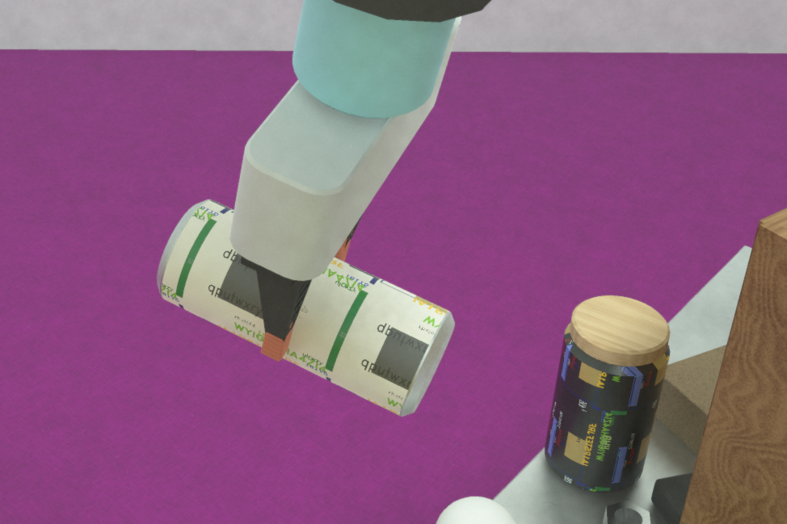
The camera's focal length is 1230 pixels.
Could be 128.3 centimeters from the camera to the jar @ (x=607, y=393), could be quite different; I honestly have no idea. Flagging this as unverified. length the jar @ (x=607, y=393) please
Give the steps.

Depth: about 95.8 cm
Opposite edges: (583, 488), (628, 298)
Span in pixels = sqrt((628 - 583)^2 + (488 - 298)^2) = 195 px
Real span = depth * span in pixels / focal length = 95.8 * 195 / 1230 = 15.2 cm
